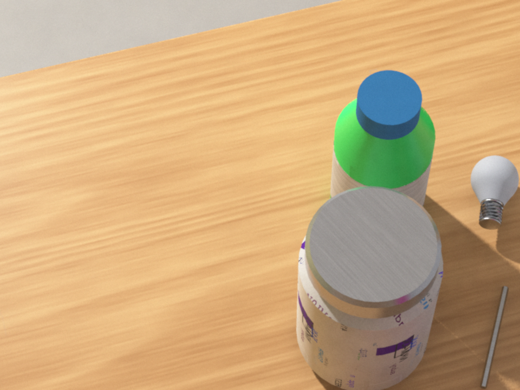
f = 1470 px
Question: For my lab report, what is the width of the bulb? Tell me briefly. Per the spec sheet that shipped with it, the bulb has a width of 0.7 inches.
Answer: It's 0.7 inches, as stated.

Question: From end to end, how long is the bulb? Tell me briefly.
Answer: 1.1 inches end to end.

